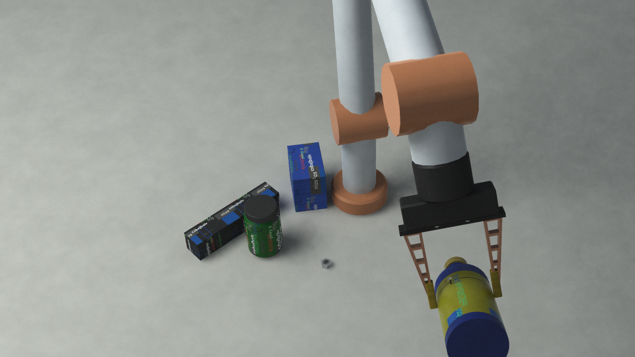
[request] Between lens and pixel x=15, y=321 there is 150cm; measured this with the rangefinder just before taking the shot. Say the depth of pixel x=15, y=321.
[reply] 150cm.
